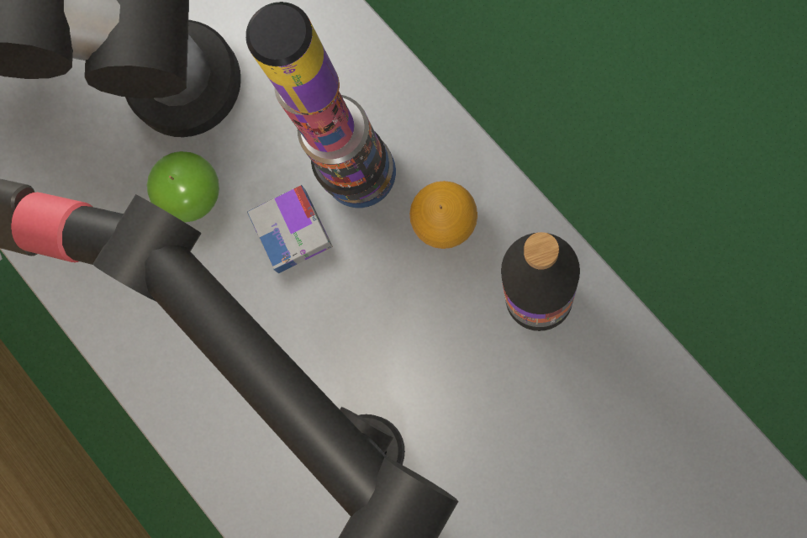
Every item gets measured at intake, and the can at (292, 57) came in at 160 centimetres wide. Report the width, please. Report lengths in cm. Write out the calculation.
160 centimetres can't be right, so I'll go by the picture.
Distance ≈ 88.1 cm
Endpoints: (267, 76), (319, 41)
Apparent size = √((319 − 267)² + (76 − 41)²) = 63 px
Focal length ≈ 1110 px
Physical size = distance × apparent size / focal length = 88.1 × 63 / 1110 = 5.0 cm
